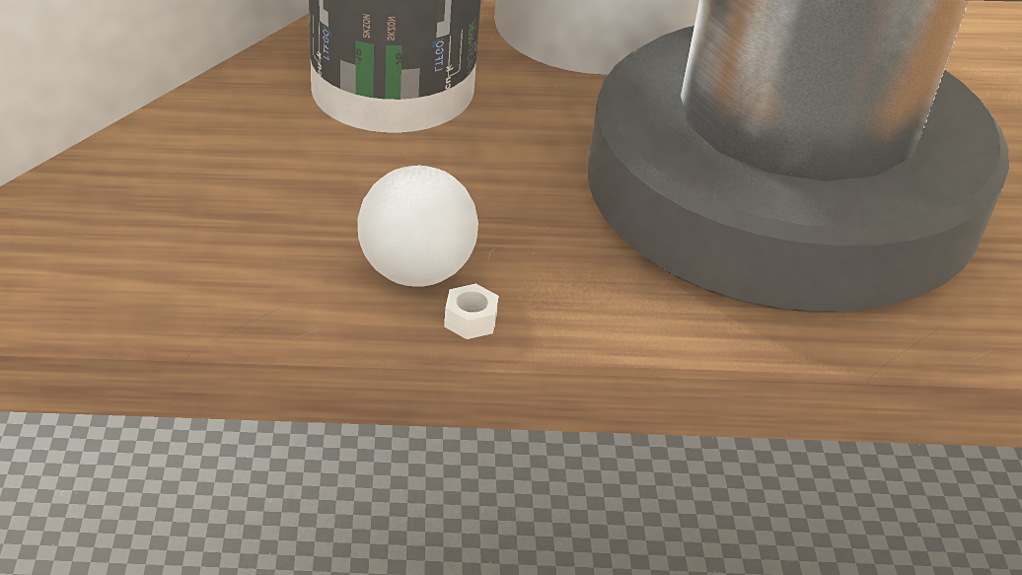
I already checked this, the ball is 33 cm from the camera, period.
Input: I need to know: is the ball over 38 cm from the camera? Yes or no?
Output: No
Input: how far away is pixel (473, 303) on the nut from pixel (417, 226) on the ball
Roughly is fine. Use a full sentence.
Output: The direct distance between pixel (417, 226) on the ball and pixel (473, 303) on the nut works out to 3 cm.
